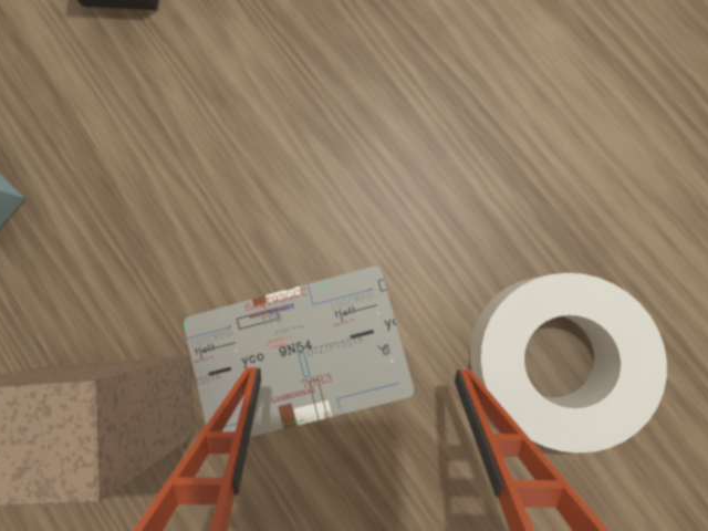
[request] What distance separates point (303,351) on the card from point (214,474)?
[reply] I'd say 6.2 centimeters.
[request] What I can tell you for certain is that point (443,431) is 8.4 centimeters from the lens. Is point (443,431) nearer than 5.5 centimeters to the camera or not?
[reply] no
